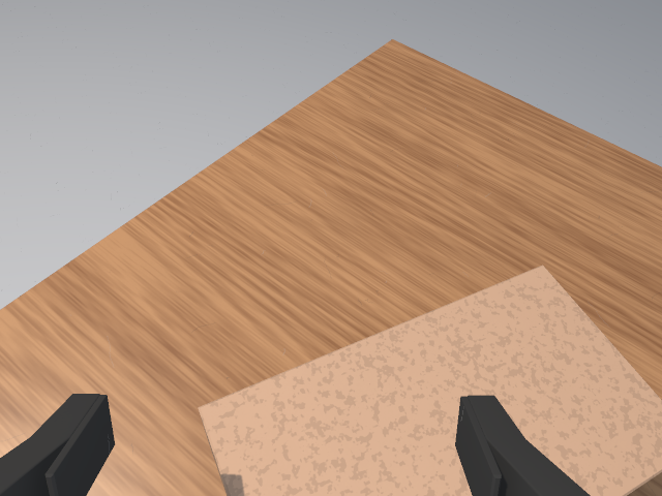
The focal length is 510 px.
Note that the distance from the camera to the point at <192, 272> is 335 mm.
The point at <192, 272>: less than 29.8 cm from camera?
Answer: no
